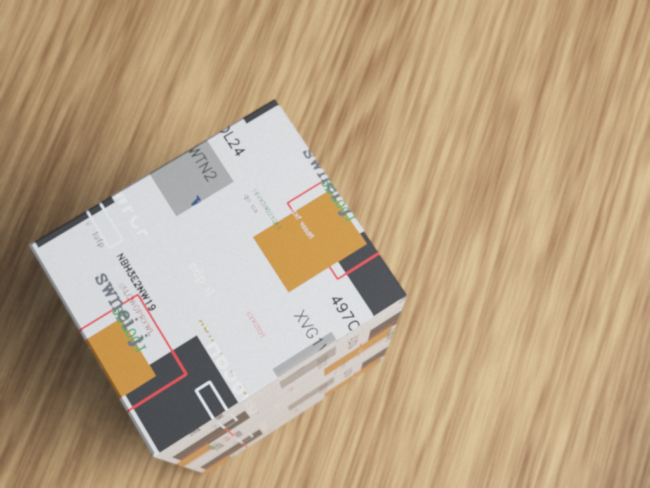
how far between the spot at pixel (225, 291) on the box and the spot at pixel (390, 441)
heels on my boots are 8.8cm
Approx. 14cm
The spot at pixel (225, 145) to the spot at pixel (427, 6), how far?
Approx. 18.1cm
